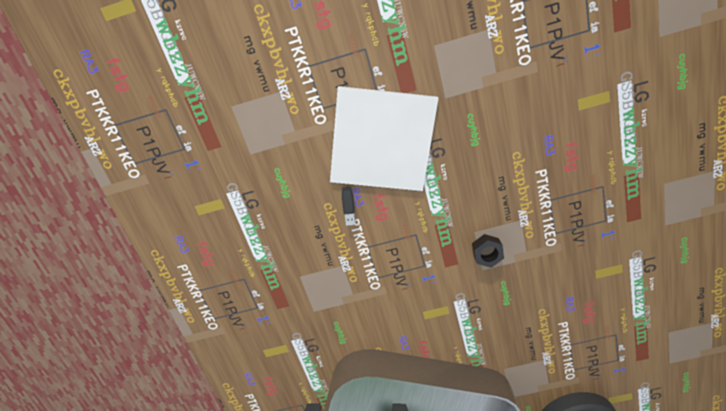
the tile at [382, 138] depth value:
0.394 m
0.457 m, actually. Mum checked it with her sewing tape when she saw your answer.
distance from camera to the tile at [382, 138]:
0.457 m
